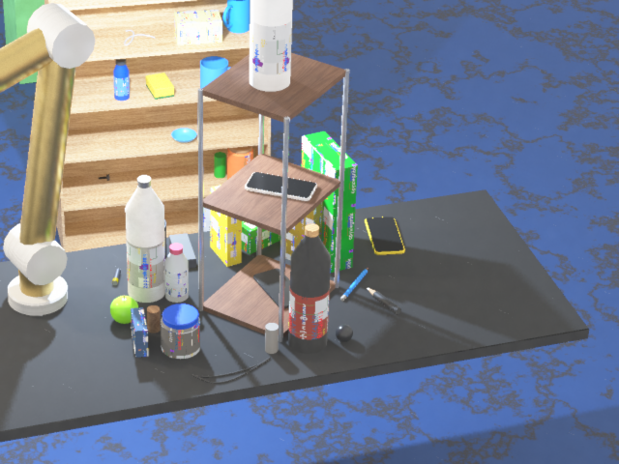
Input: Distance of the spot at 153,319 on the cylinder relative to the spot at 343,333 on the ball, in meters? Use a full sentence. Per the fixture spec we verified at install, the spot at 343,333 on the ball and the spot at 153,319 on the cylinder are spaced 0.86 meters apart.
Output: A straight line from the spot at 343,333 on the ball to the spot at 153,319 on the cylinder would be 0.86 meters long.
